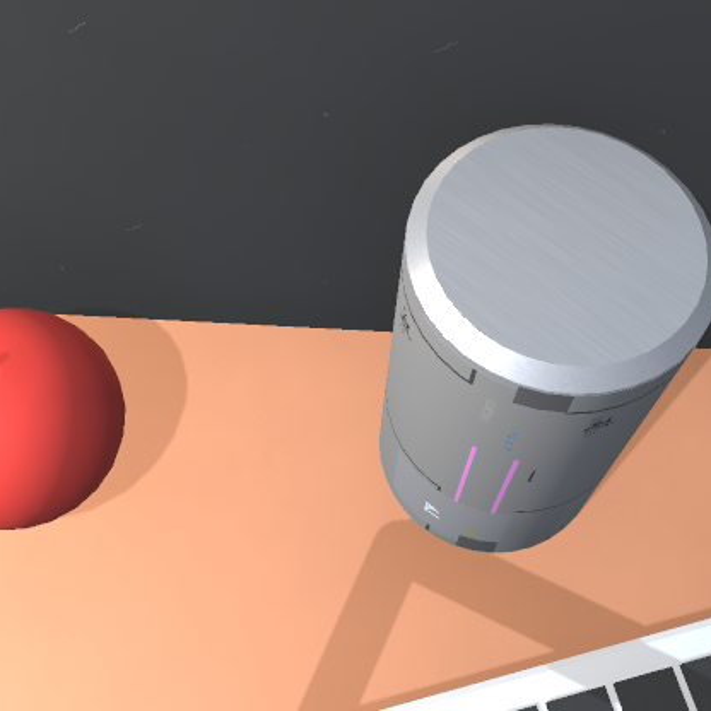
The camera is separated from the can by 21 cm.
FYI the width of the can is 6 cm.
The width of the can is 6 cm.
